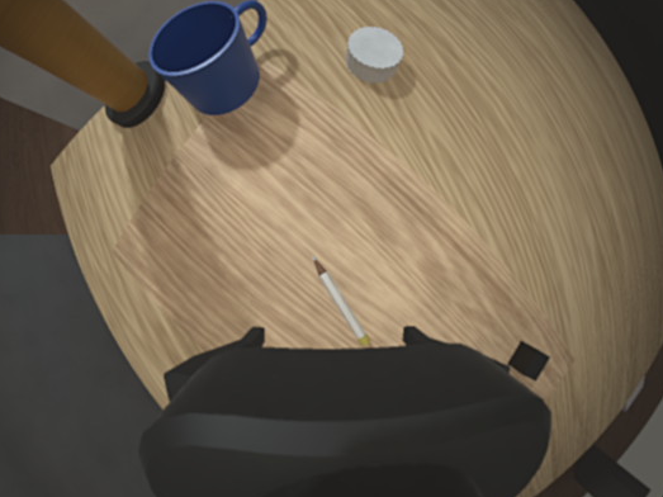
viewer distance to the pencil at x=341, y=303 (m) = 0.261
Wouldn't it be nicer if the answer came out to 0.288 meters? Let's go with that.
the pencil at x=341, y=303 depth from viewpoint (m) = 0.261
